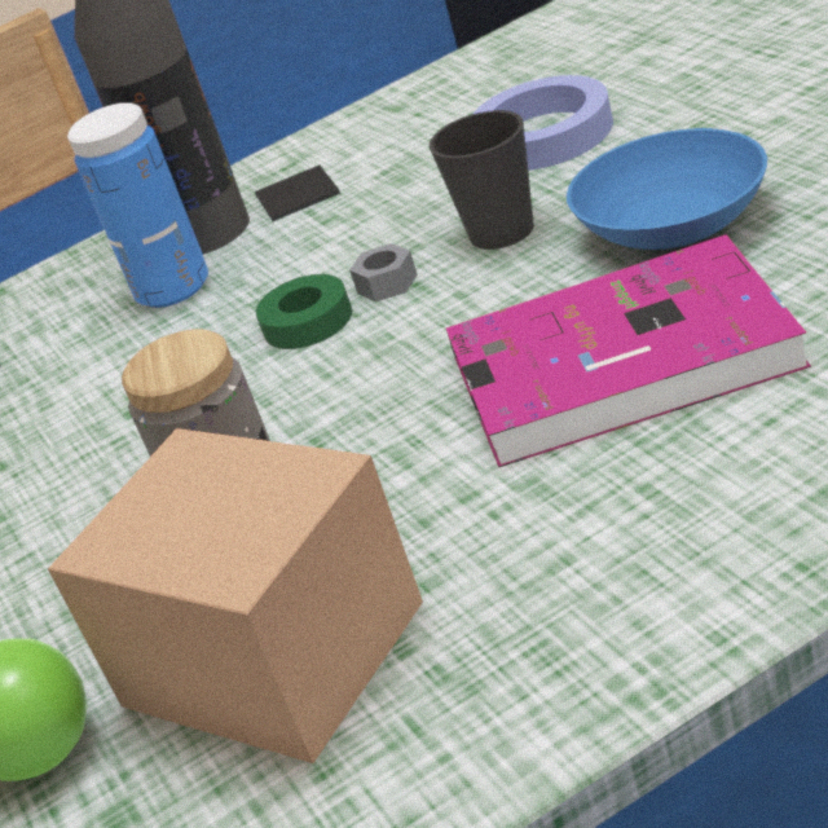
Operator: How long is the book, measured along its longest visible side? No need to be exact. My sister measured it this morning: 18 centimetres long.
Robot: The overall length of the book works out to 18 centimetres.
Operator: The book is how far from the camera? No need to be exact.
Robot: The z-distance from the camera to the book is 83 centimetres.
